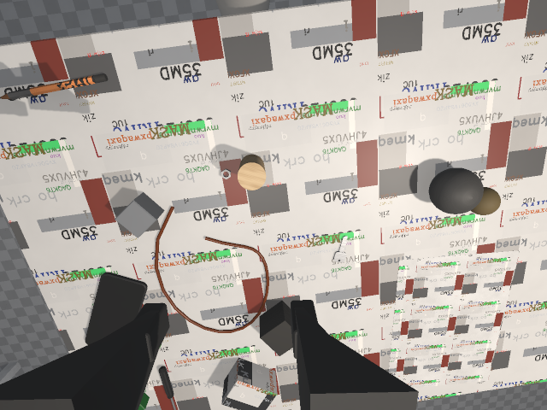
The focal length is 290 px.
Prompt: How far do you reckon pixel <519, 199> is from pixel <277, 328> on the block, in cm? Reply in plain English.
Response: roughly 43.6cm

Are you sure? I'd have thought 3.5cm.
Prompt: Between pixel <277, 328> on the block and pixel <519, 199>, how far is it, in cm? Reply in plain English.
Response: That's roughly 43.6cm.

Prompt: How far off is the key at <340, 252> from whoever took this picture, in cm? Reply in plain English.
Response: Close to 47.6cm.

